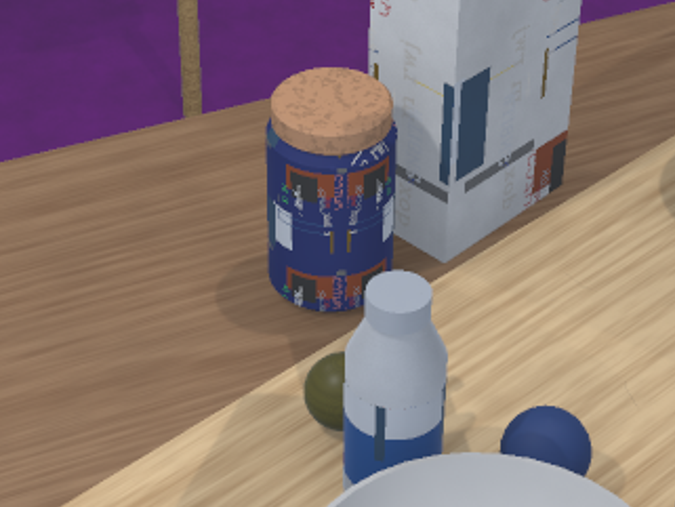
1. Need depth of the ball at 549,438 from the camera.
around 87.7 cm
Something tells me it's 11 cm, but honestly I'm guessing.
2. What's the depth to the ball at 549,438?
around 87.7 cm
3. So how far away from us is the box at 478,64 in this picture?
around 97.8 cm
